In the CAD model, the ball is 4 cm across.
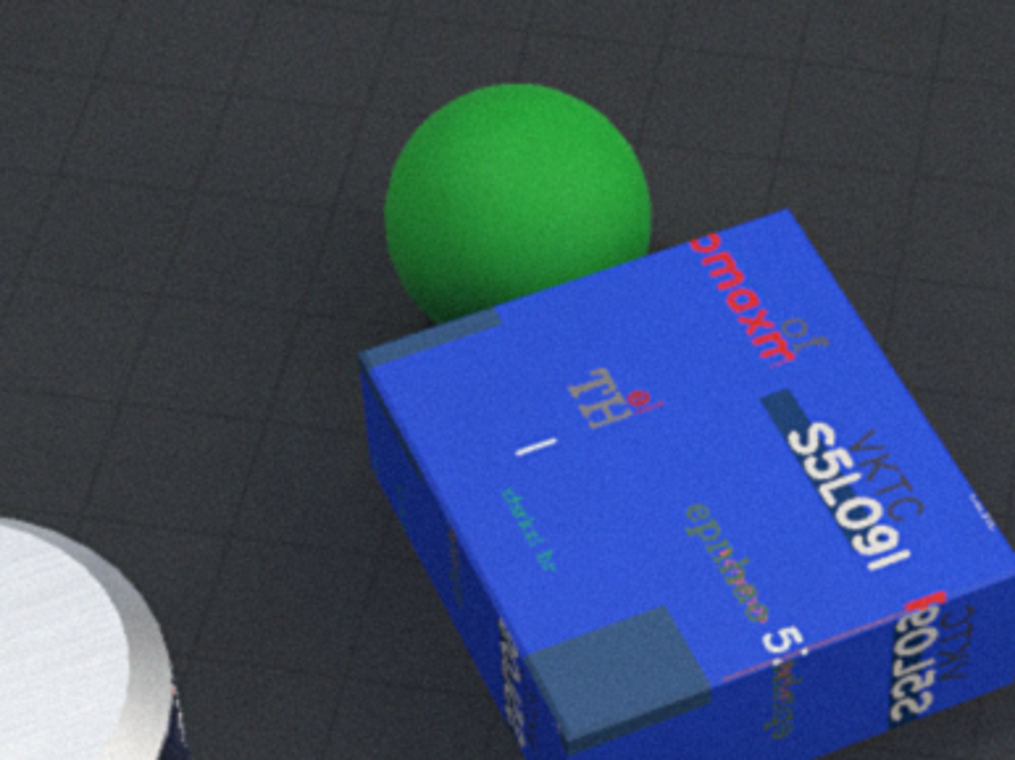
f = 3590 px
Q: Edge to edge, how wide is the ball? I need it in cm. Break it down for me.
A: Actual span = 4.0 cm (given)
There's nothing to calculate: the width is 4.0 cm.
